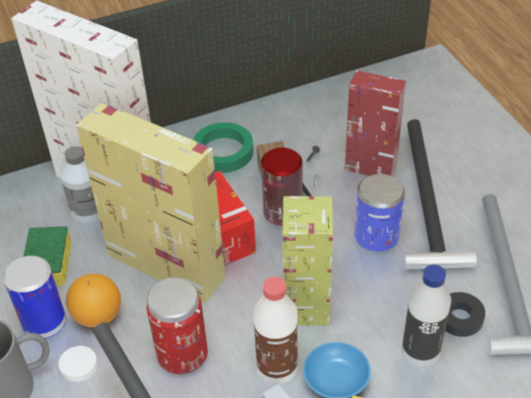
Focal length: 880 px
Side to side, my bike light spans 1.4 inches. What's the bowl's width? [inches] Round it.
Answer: The bowl has a width of 4 inches.
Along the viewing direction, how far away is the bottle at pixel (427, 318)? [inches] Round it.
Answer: The distance between the lens and the bottle at pixel (427, 318) is 47 inches.
